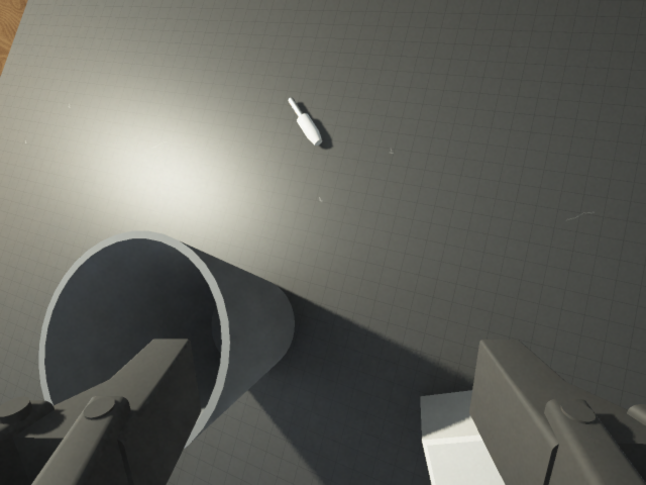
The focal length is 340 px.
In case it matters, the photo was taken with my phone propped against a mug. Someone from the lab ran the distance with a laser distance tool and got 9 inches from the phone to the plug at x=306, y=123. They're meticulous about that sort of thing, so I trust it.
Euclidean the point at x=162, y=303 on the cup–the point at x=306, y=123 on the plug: 6 inches.
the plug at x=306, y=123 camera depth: 9 inches.
